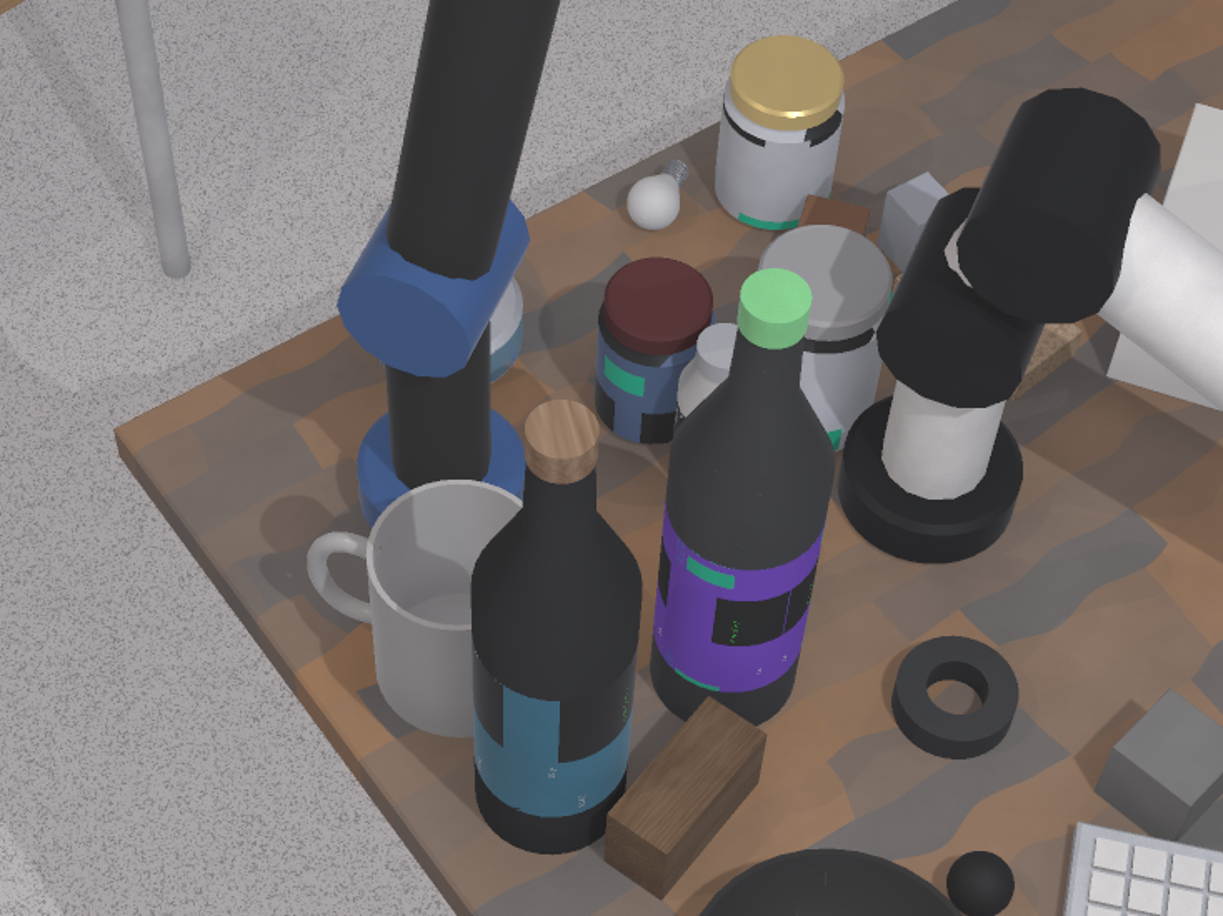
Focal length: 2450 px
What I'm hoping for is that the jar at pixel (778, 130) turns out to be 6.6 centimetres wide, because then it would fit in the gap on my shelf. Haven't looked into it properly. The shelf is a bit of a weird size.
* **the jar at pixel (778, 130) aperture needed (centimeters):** 6.8
